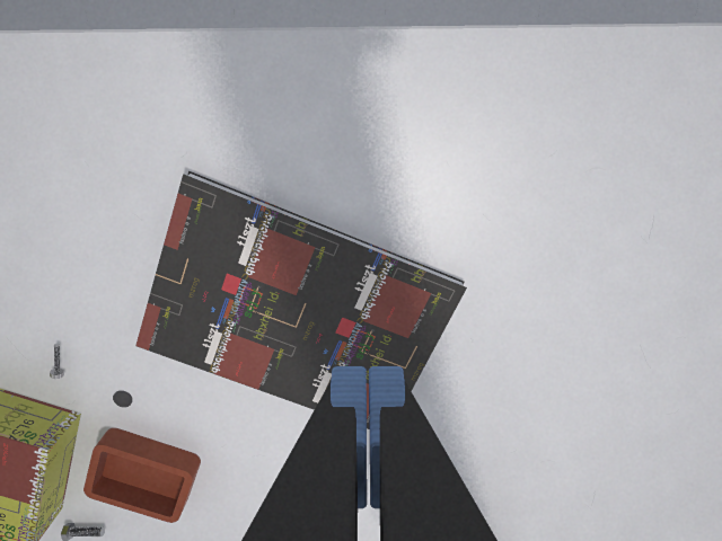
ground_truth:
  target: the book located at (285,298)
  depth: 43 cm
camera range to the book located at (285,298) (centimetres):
43
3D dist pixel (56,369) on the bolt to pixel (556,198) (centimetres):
47.4
